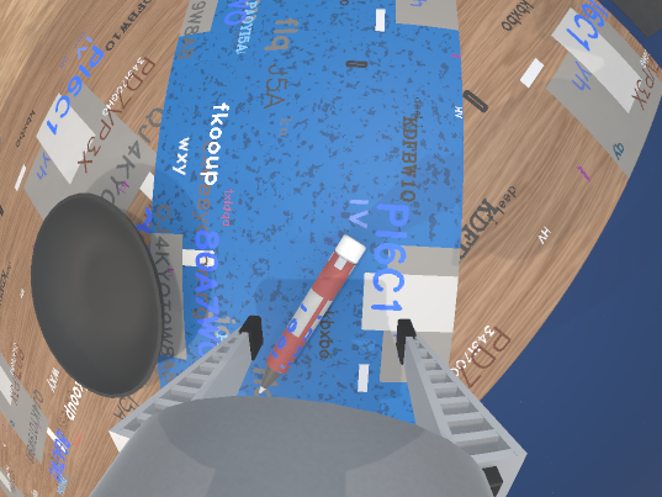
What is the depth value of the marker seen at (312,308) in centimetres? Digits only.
19
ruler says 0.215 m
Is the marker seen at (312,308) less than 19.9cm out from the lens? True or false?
False
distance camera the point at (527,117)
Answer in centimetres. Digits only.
20.9
